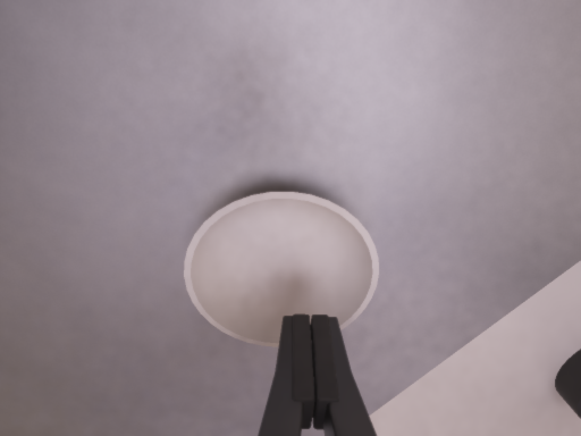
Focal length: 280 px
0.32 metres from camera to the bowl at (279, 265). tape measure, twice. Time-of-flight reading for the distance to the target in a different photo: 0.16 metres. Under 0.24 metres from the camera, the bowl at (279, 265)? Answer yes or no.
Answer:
No
